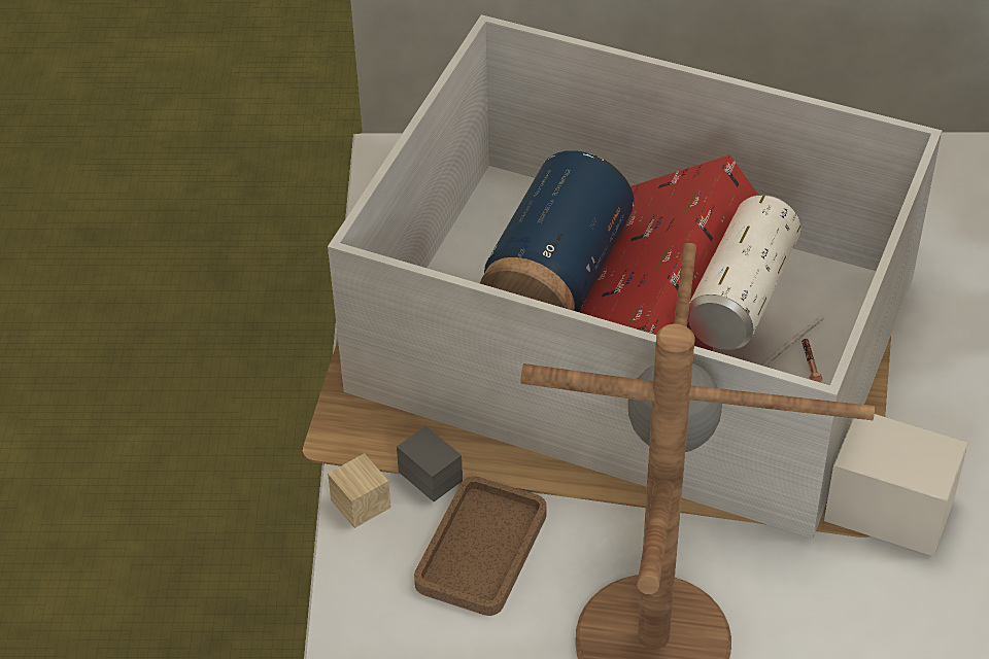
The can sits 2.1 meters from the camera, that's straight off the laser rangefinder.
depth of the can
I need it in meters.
2.1 meters
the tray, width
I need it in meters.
0.1 meters
